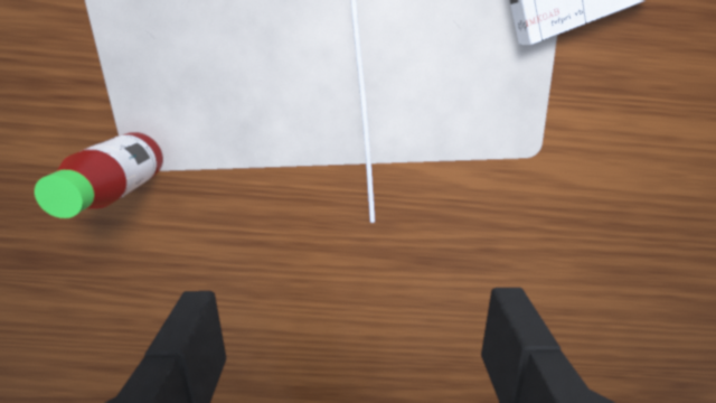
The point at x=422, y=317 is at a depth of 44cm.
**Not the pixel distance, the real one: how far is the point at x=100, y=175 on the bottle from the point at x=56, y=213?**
3.7cm

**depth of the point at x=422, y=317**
44cm

